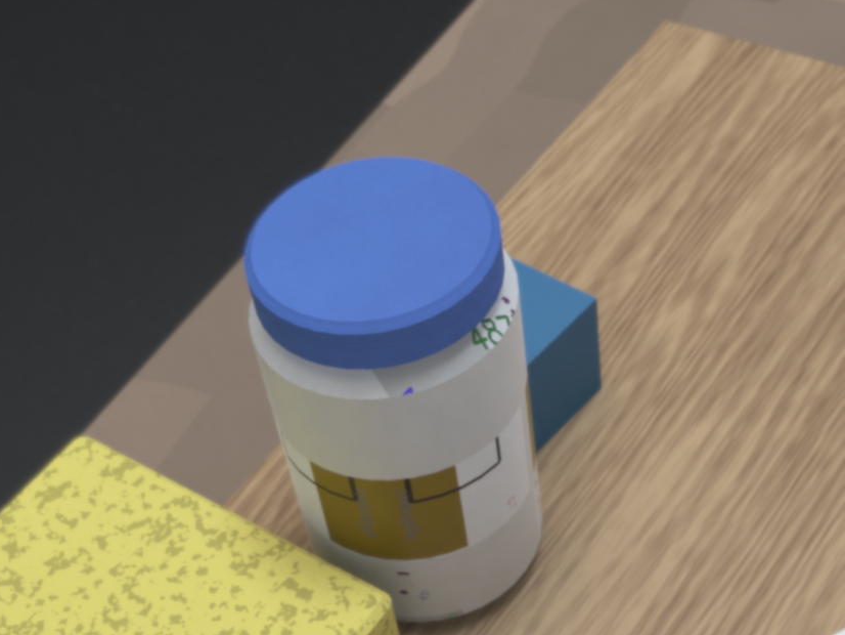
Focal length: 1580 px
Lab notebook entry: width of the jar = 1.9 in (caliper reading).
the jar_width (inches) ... 1.9
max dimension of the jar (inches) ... 3.7
